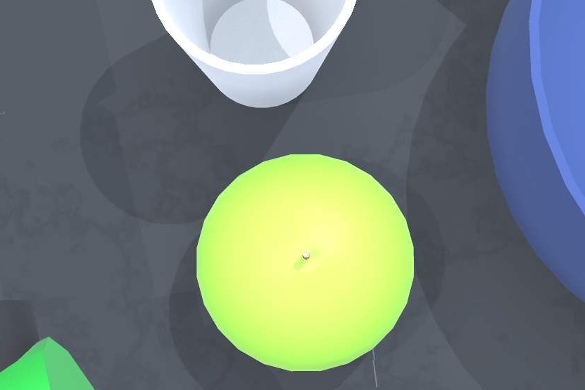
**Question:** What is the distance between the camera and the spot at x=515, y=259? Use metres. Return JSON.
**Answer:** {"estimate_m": 0.524}

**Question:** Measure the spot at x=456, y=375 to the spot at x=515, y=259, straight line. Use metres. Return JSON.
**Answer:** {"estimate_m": 0.05}

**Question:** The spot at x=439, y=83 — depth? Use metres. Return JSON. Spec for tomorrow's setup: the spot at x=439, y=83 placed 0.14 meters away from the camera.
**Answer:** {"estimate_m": 0.531}

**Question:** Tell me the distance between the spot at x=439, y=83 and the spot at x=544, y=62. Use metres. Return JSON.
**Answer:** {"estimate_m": 0.041}

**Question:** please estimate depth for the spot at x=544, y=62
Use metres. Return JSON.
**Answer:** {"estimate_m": 0.528}

